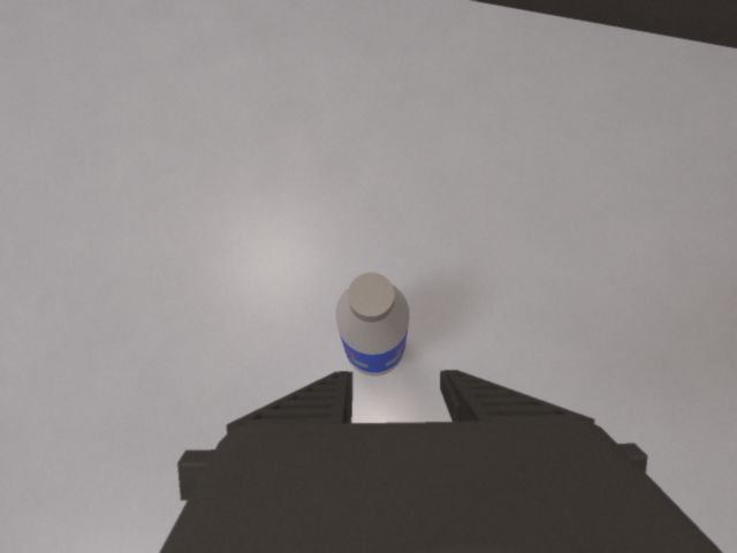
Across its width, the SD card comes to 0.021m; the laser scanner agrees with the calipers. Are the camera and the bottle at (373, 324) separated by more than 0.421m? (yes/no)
No
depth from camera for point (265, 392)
Approx. 0.441m
